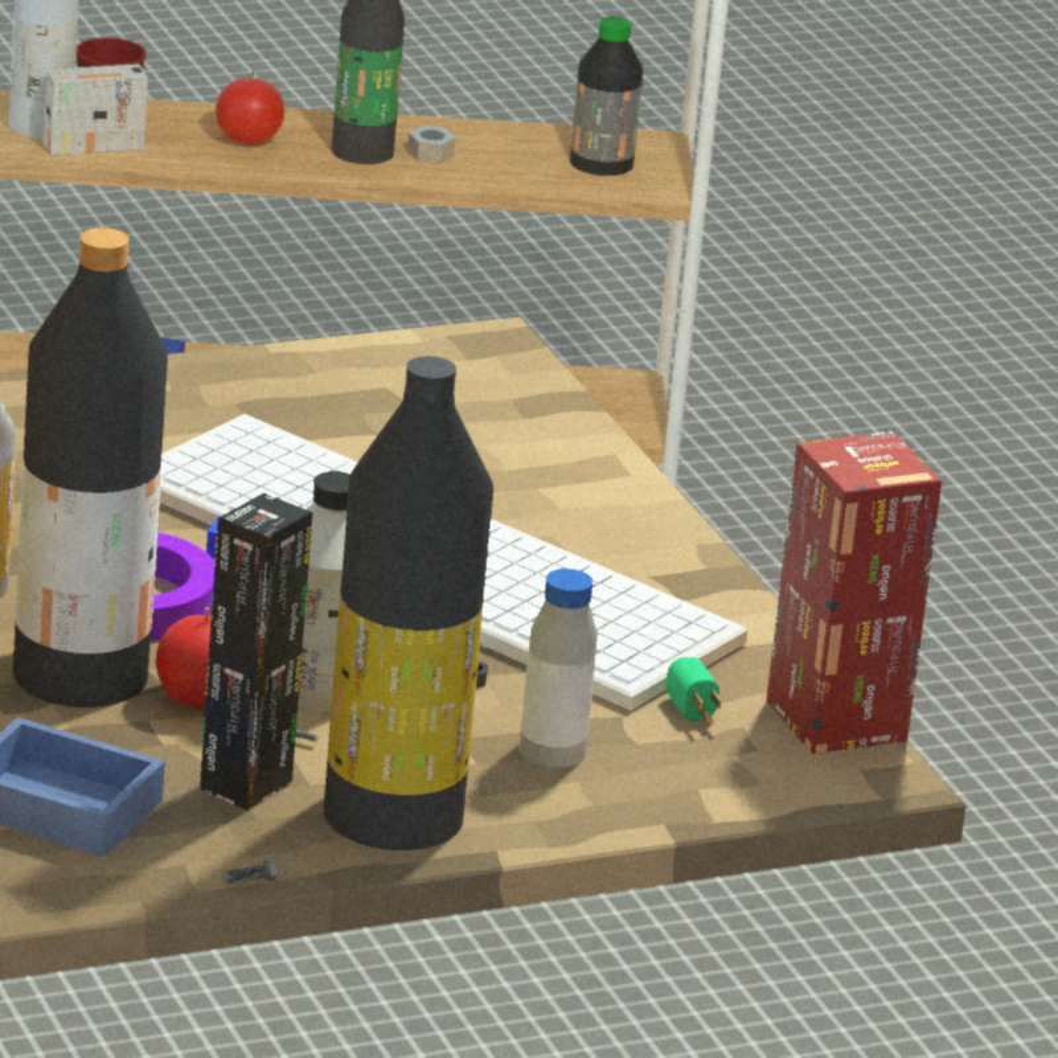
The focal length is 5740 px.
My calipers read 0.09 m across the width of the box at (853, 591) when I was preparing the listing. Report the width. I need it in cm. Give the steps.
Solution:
True span = 9.0 cm (your figure)
There's nothing to calculate: the width is 9.0 cm.
